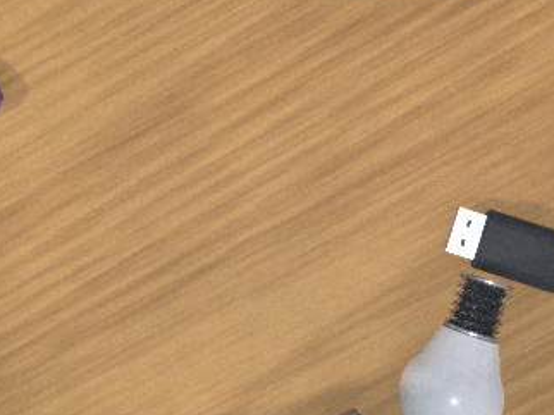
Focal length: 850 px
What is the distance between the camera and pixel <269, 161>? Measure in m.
Around 0.275 m.
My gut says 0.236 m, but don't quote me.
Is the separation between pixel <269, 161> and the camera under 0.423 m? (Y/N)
Y
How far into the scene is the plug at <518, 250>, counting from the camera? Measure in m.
Depth: 0.26 m.
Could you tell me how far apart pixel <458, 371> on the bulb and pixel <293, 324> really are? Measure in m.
It's about 0.055 m.
